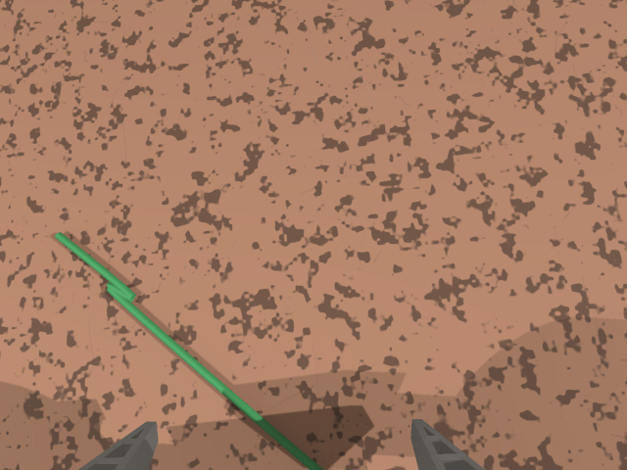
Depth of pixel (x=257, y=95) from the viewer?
Seen from the camera, pixel (x=257, y=95) lies at a depth of 7.2 inches.
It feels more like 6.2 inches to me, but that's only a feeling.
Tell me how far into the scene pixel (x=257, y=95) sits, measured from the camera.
The camera sees pixel (x=257, y=95) at a depth of 7.2 inches.
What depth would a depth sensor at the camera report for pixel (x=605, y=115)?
Pixel (x=605, y=115) sits 6.6 inches from the camera.
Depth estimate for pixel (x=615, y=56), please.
The distance between the lens and pixel (x=615, y=56) is 6.8 inches.
